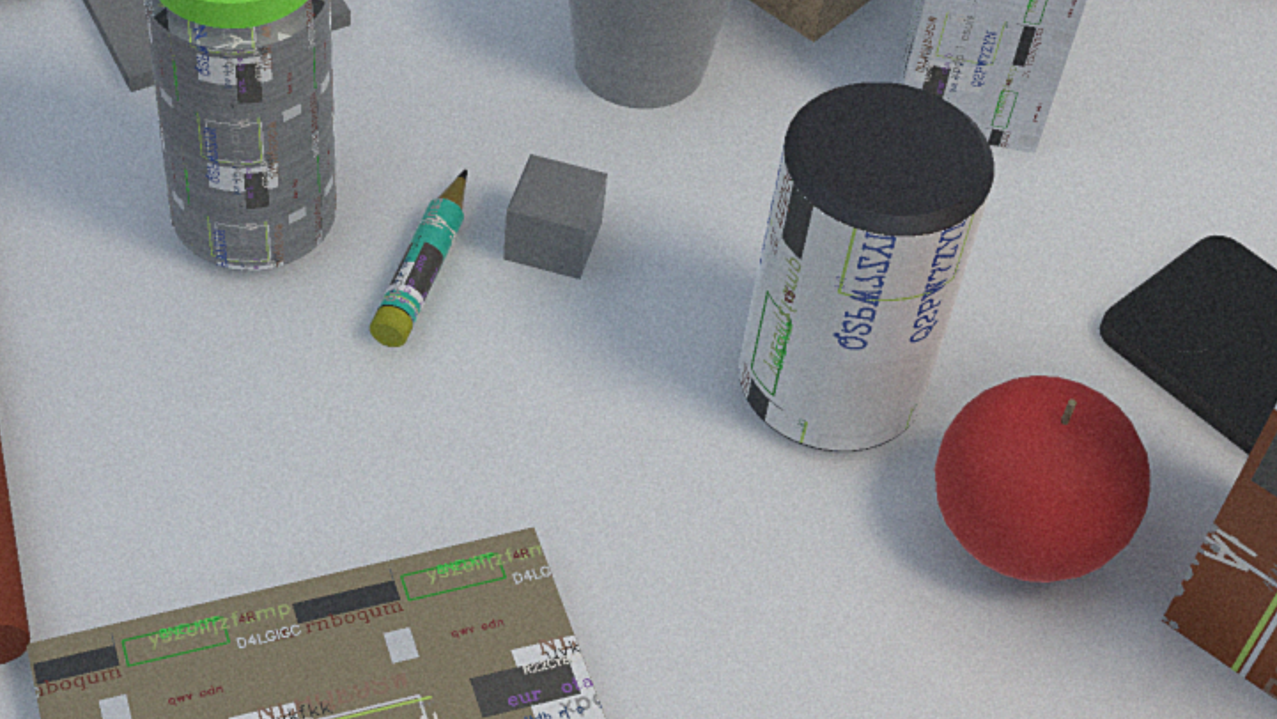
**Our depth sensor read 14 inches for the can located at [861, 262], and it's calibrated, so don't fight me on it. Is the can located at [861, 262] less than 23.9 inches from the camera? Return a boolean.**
true

